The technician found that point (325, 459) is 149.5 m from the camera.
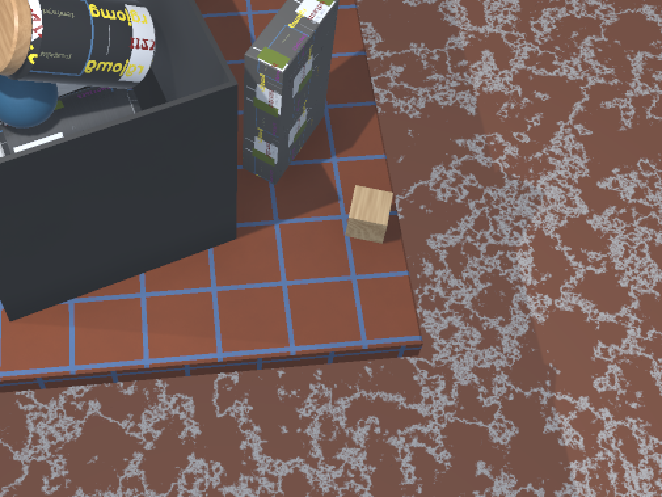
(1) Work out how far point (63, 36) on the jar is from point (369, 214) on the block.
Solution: It comes to 28.9 cm.
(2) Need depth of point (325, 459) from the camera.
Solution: 149.5 m can't be right. It looks like about 149.5 cm.
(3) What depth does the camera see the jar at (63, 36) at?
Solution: The depth is 76.4 cm.
